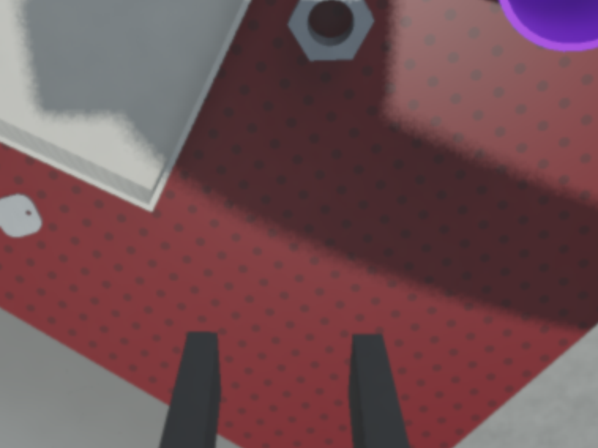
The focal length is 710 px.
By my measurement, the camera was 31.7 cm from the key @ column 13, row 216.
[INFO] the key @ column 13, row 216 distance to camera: 31.7 cm
